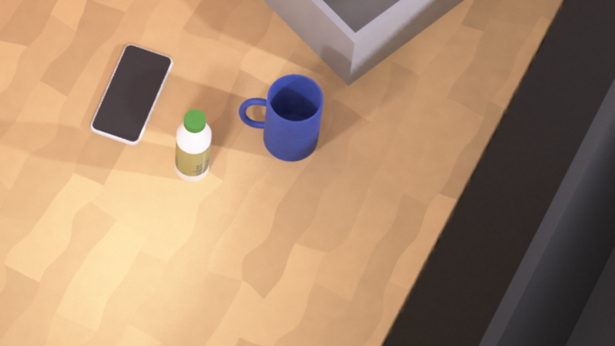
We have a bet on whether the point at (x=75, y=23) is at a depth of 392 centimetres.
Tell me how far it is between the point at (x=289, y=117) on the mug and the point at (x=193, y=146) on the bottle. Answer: 19 centimetres
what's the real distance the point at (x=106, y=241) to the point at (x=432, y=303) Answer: 111 centimetres
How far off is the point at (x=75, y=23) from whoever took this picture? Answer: 452 centimetres
